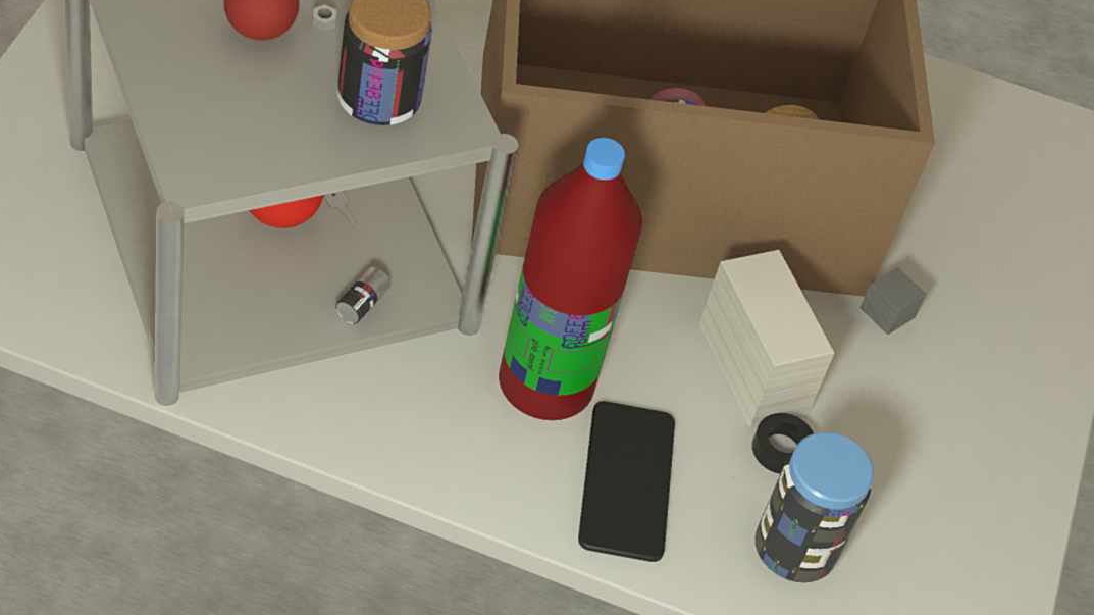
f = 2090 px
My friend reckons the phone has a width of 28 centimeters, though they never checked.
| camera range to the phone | 181 centimeters |
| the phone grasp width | 7 centimeters |
